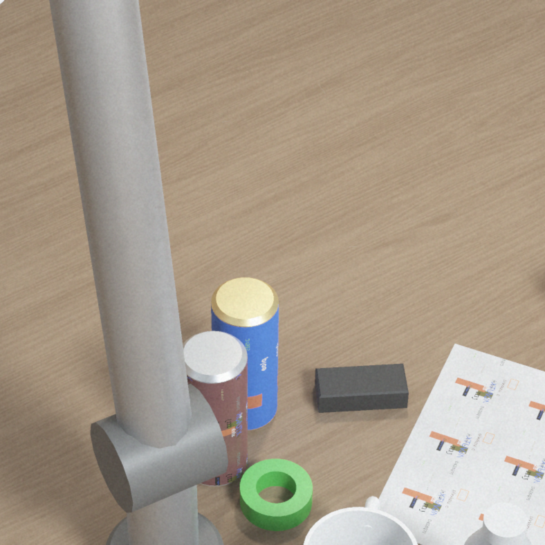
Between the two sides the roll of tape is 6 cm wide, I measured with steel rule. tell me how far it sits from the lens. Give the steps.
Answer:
Actual span = 6.0 cm (your figure)
Opposite edges: (240, 494), (312, 494)
Span in the image = 312 - 240 = 72 px
Focal length ≈ 1870 px
Depth = focal length * actual span / span in the image = 1870 * 6.0 / 72 = 155.8 cm
